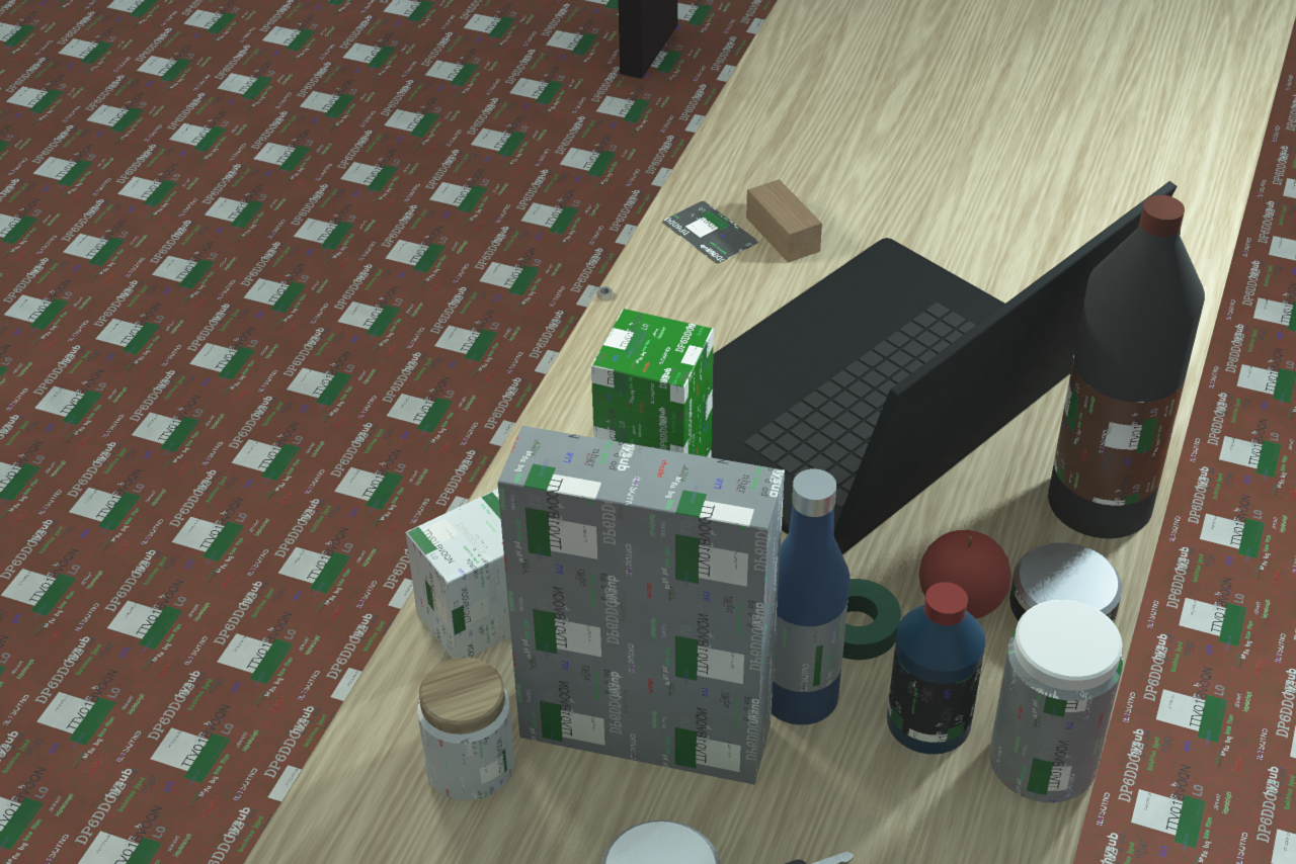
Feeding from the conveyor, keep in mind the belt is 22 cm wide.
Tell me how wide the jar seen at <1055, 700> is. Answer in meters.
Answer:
0.08
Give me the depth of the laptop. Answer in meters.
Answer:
1.8
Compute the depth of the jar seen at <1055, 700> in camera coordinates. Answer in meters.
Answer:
1.36
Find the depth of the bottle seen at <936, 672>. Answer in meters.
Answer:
1.41
